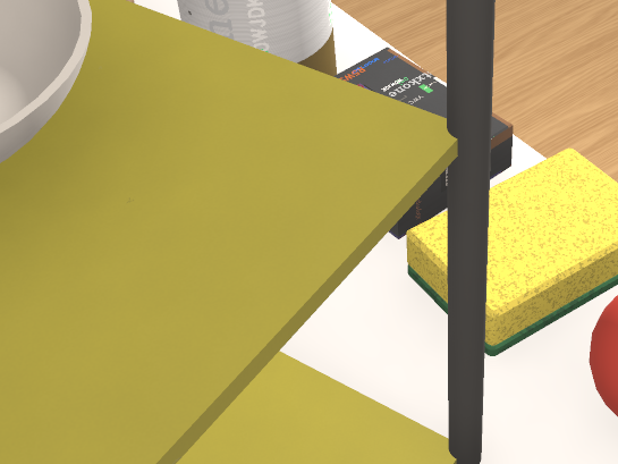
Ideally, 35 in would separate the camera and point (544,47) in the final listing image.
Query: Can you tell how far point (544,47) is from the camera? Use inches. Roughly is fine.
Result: Around 83 in.
